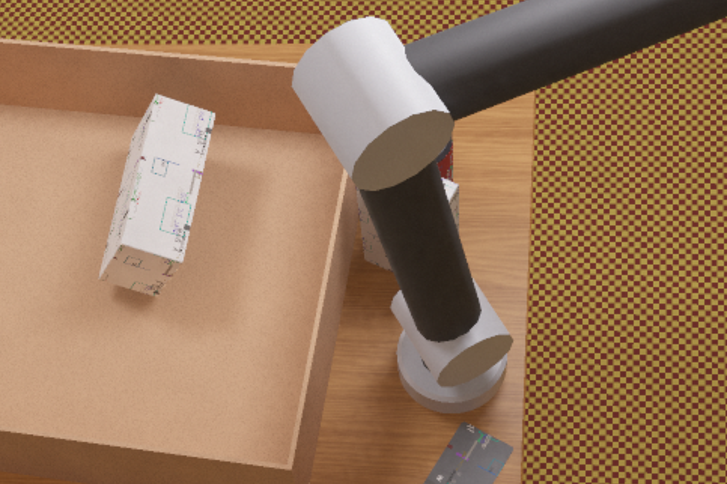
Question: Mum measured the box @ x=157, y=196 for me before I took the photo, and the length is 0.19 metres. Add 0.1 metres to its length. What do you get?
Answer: 0.29 metres

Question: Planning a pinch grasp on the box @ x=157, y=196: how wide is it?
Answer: 0.07 metres

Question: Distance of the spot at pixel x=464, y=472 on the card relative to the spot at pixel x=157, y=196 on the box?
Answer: 0.4 metres

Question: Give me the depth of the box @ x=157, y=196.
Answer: 1.63 metres

